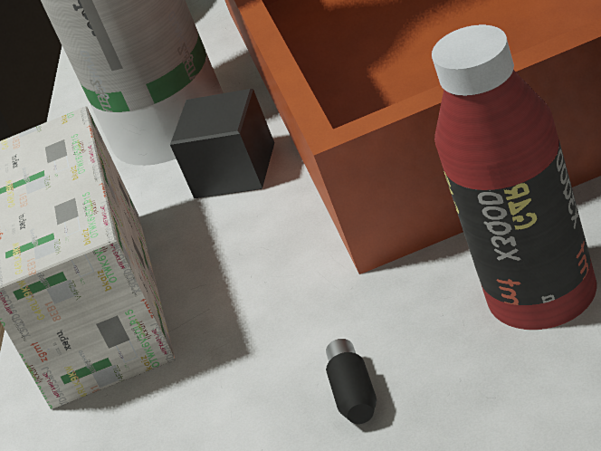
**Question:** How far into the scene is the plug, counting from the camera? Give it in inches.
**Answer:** 23.5in

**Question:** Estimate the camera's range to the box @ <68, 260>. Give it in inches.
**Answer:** 25.1in

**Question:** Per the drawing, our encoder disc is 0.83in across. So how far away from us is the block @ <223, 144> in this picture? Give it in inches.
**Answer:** 29.5in

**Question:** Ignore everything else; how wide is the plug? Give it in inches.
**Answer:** 0.7in

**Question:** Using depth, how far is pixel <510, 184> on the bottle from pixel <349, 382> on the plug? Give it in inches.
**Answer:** 4.3in

